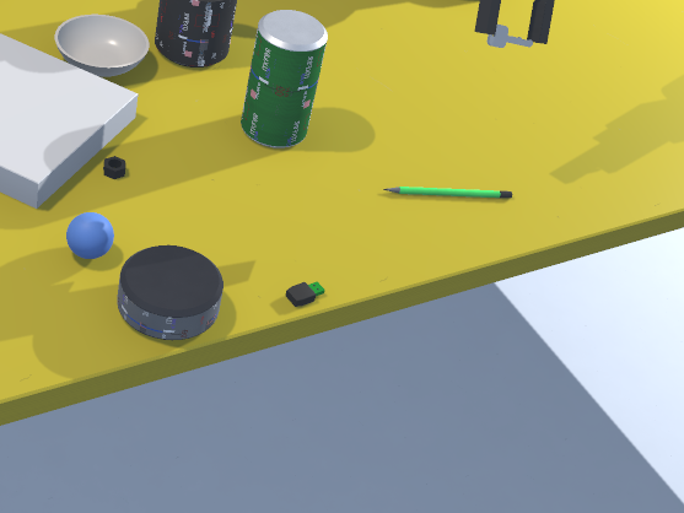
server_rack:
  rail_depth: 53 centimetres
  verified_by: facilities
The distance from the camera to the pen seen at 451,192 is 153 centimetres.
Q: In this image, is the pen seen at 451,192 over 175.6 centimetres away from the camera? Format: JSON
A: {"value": false}
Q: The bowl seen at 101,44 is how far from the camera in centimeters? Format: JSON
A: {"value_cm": 161.1}
